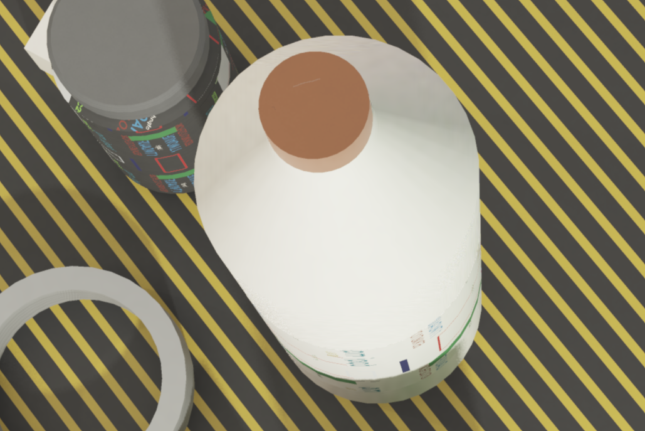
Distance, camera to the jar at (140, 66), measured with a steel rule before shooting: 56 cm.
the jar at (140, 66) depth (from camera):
56 cm.
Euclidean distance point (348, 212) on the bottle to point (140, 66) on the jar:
14.5 cm.
